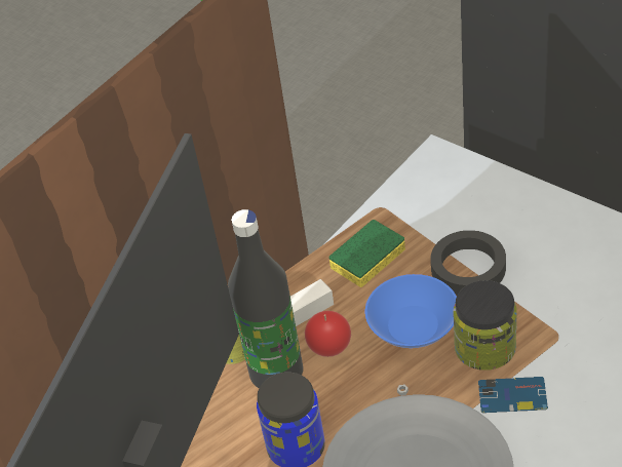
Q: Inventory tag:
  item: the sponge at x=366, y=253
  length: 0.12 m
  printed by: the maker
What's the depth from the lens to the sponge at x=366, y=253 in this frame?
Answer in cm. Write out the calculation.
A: Real span ~ 12.0 cm, as given
Edges: (342, 274), (392, 231)
Span in the image = sqrt((392 - 342)**2 + (274 - 231)**2) = 66 px
Focal length ~ 1280 px
Distance = focal length * real span / span in the image = 1280 * 12.0 / 66 = 232.7 cm
